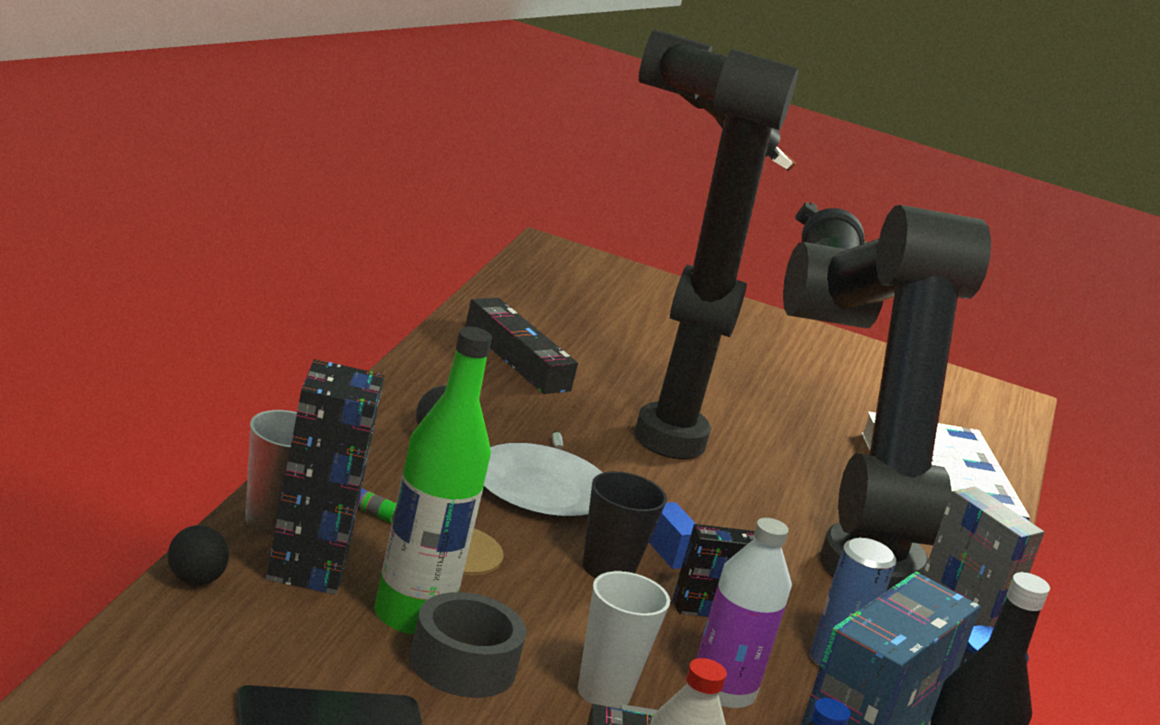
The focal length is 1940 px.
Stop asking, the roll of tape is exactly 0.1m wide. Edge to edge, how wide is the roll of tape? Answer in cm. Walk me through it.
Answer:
Physical size = 10.0 cm (given)
There's nothing to calculate: the width is 10.0 cm.
